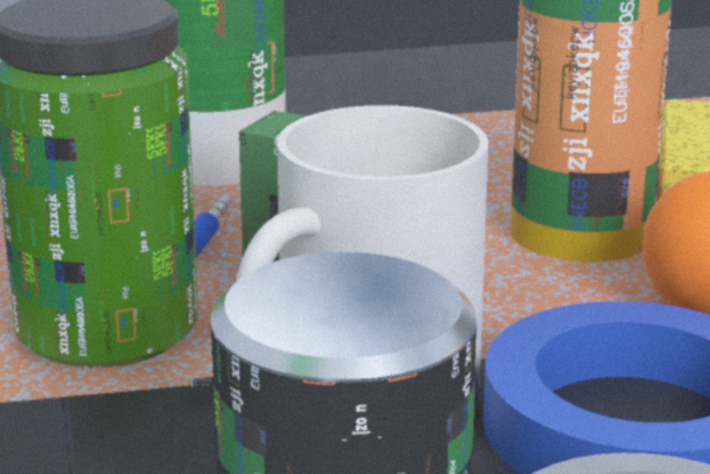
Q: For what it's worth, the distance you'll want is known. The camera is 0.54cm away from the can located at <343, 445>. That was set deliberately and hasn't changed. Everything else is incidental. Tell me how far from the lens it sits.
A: Roughly 41.4cm. The 0.54cm figure must have the wrong number or unit.
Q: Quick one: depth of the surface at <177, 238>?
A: 62.2cm
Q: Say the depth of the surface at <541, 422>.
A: 54.7cm
